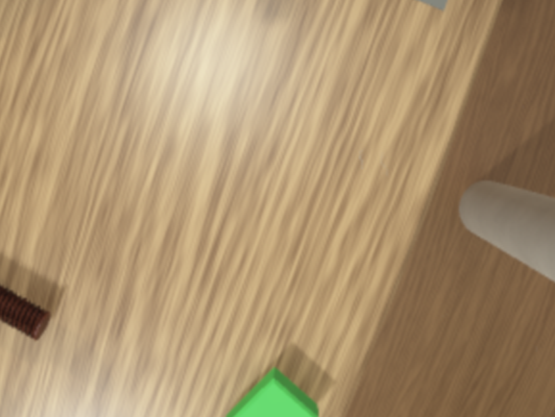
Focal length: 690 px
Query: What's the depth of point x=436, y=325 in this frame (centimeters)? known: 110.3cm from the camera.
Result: 110.3
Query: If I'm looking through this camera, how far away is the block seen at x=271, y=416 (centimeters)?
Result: 22.6
